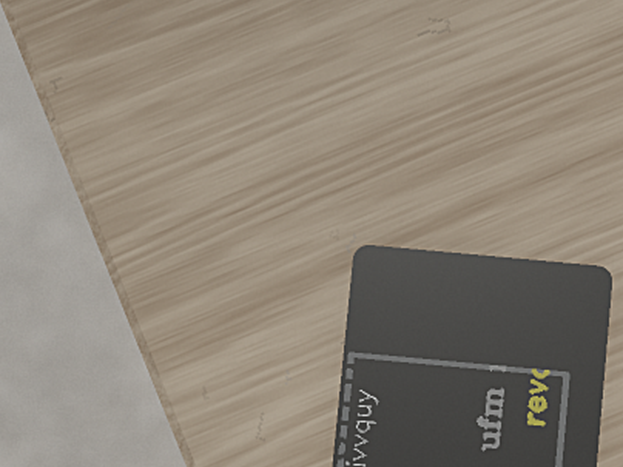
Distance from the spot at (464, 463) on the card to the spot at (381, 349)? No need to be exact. Approximately 3 cm.
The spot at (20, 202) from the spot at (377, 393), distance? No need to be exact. approx 92 cm
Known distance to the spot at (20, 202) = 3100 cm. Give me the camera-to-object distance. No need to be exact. It looks closer to 161 cm, so I'd double-check that 3100 cm.
